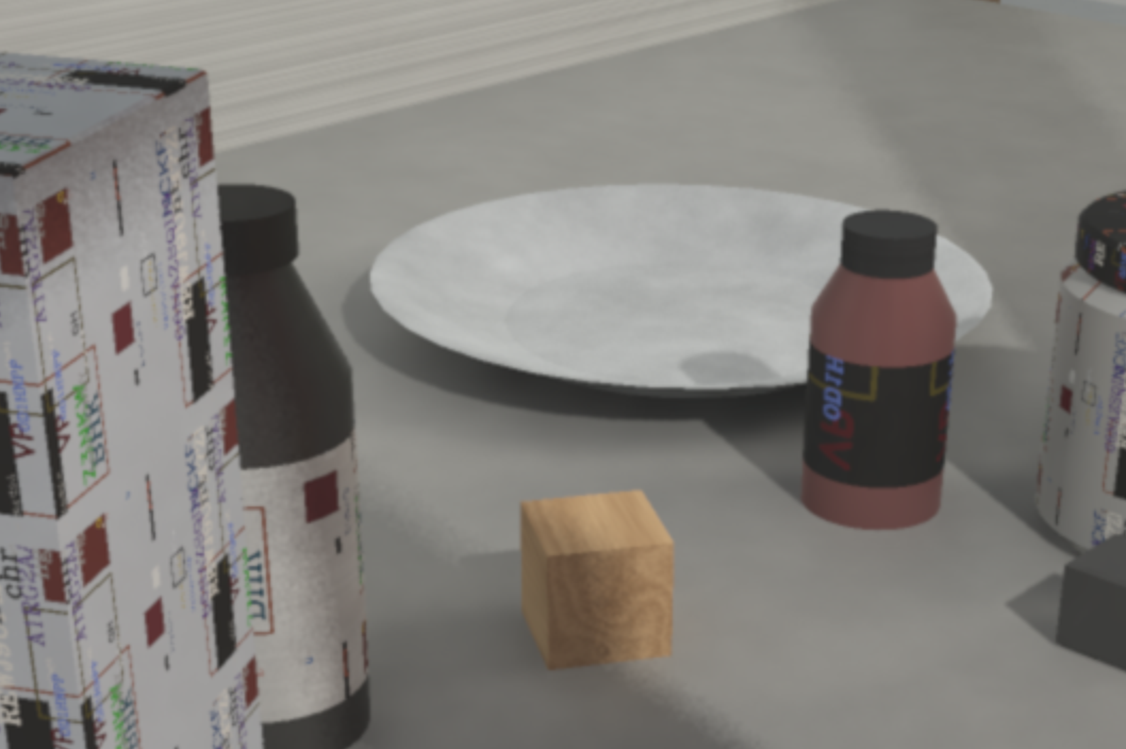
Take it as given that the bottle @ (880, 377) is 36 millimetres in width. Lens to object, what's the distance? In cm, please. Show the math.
Physical span = 3.6 cm (as stated)
Endpoints: (806, 364), (951, 375)
Span in pixels = √((951 − 806)² + (375 − 364)²) = 145 px
Focal length ≈ 2050 px
Depth = focal length × physical span ÷ span in pixels = 2050 × 3.6 ÷ 145 = 50.9 cm
